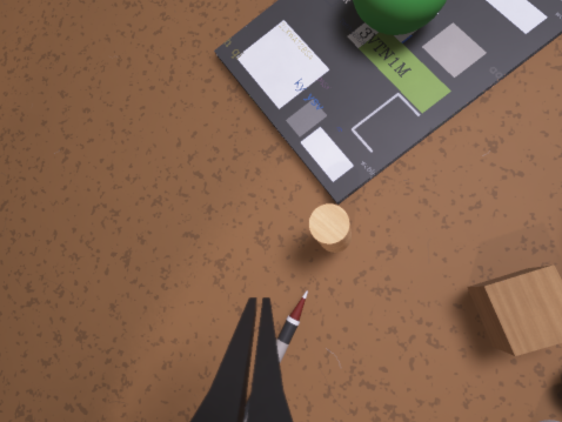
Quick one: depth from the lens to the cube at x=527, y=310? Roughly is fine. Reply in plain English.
Approximately 23 centimeters.
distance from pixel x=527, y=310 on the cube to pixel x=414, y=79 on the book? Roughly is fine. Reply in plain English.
Straight line: 17 centimeters.
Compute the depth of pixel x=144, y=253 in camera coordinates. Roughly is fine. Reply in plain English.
32 centimeters or so.
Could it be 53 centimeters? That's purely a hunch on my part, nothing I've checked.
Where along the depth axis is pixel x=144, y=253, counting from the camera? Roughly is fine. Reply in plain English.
I'd estimate 32 centimeters.
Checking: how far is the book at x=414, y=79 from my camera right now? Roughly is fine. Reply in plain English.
About 30 centimeters from the camera.
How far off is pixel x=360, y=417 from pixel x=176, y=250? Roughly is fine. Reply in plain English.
About 17 centimeters apart.
